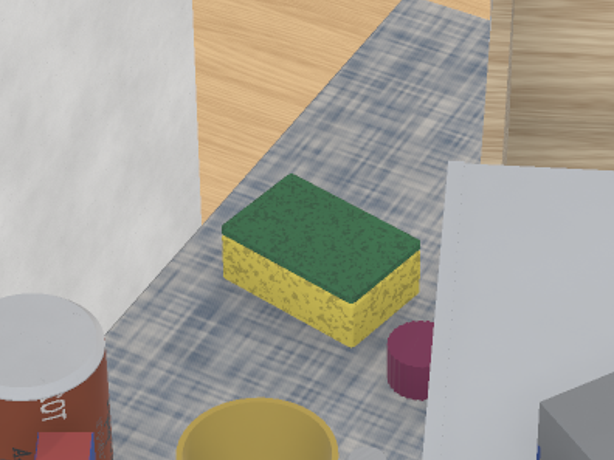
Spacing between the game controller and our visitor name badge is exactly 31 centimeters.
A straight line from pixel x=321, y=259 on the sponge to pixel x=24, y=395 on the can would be 23.3 centimeters long.
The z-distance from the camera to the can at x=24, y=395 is 145.1 centimeters.
